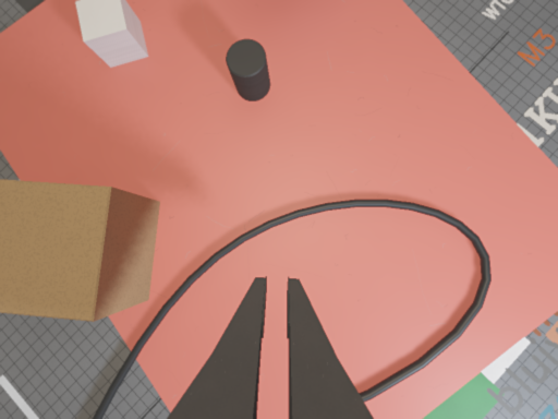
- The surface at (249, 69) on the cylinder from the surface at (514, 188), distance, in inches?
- 7.6 inches.
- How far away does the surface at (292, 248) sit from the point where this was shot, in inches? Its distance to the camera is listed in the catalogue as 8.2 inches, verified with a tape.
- 8.2 inches.
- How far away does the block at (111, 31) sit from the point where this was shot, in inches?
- 7.9 inches.
